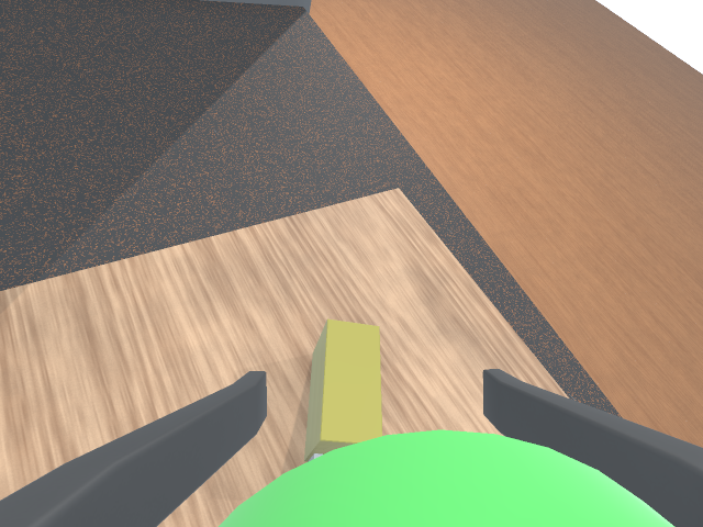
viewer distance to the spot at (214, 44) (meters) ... 0.494
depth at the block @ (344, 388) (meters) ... 0.225
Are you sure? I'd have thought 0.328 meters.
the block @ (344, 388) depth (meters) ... 0.225
